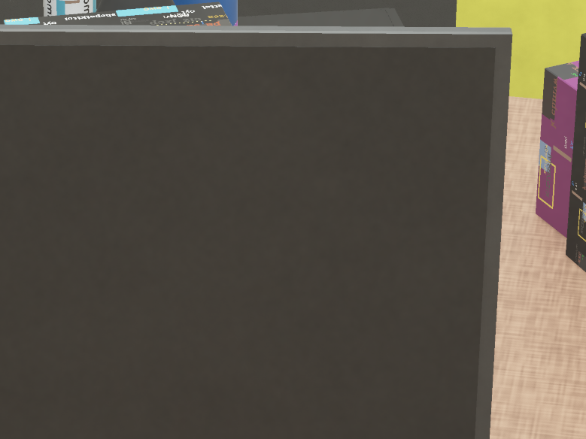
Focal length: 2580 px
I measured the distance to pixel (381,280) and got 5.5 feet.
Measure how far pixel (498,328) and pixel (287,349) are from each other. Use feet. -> About 1.8 feet.
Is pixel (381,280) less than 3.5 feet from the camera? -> No.
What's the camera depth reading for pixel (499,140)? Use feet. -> About 5.3 feet.
